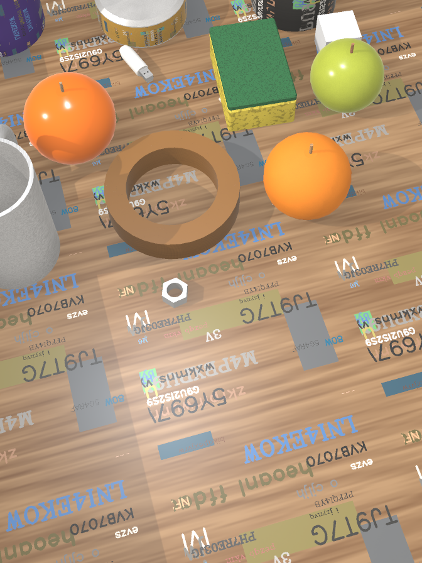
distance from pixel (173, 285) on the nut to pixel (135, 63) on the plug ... 22.8 centimetres
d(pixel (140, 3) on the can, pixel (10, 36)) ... 12.2 centimetres
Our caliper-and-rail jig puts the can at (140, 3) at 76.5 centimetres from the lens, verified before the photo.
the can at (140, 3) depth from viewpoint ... 76.5 centimetres
